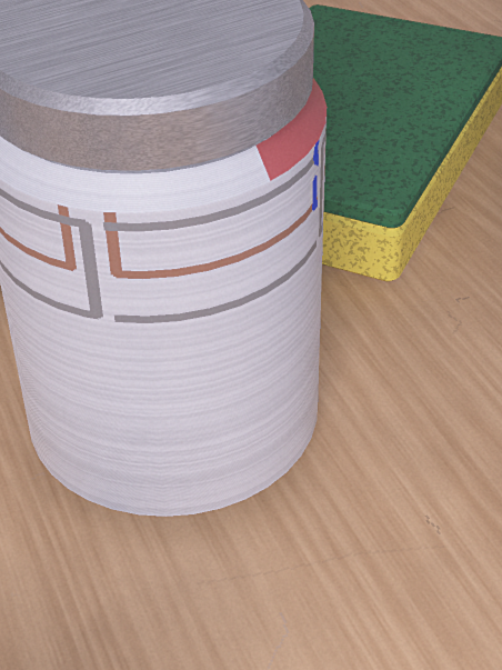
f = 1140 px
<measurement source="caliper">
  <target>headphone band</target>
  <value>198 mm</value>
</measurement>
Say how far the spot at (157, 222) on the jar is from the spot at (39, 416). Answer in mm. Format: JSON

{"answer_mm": 70}

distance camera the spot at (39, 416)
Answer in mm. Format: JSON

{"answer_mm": 252}

